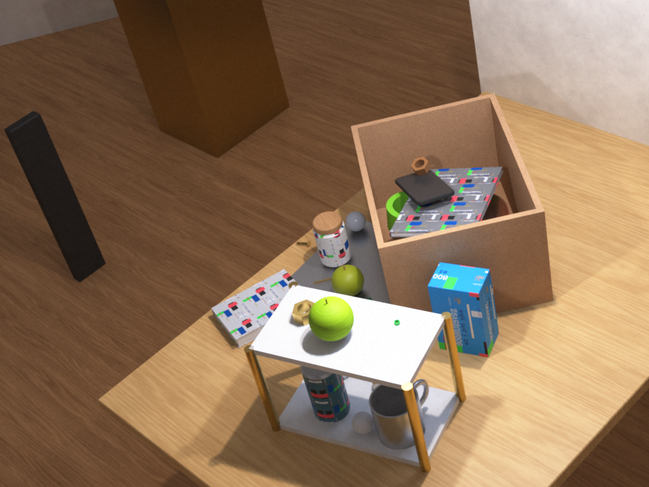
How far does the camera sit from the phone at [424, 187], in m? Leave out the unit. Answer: 2.15
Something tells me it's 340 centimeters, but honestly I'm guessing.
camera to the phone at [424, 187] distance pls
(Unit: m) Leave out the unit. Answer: 2.15
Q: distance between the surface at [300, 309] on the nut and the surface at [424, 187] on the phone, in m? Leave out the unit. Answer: 0.41
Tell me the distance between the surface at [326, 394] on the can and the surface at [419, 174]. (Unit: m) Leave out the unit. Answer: 0.54
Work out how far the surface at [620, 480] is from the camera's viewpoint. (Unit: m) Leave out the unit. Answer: 2.55
